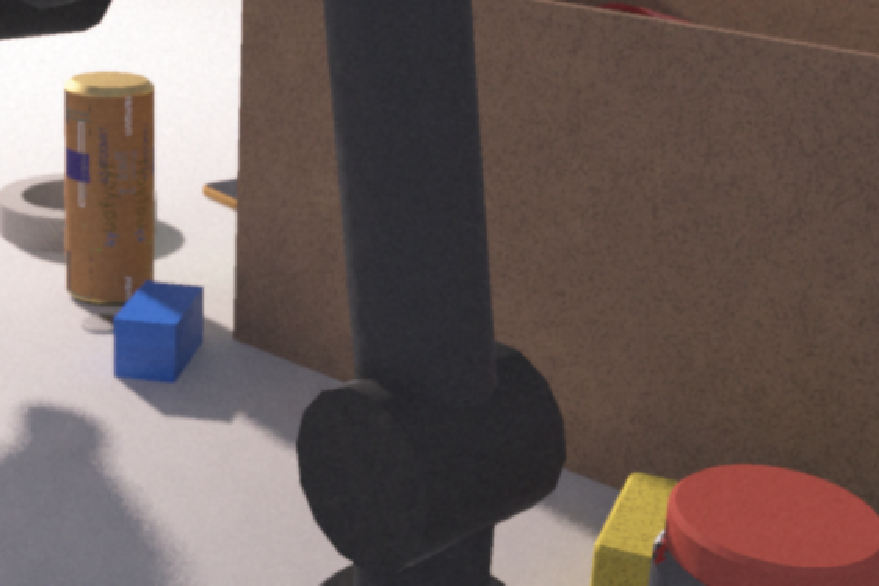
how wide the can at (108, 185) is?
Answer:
52 millimetres
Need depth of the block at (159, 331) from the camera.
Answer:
743 millimetres
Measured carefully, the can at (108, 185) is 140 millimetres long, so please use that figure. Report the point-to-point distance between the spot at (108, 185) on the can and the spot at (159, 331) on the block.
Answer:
120 millimetres
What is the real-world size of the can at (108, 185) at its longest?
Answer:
140 millimetres
